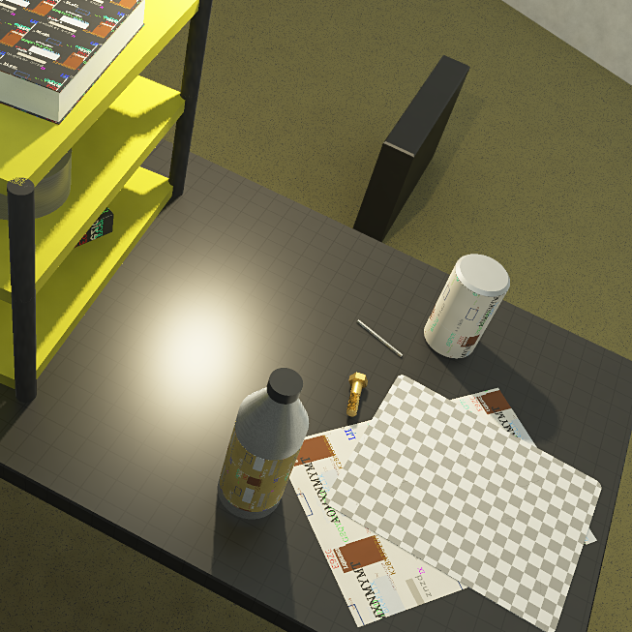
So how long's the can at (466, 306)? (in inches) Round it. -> 5
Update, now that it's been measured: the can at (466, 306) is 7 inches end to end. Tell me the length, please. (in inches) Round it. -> 7
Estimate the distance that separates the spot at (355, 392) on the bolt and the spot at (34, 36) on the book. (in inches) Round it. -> 26
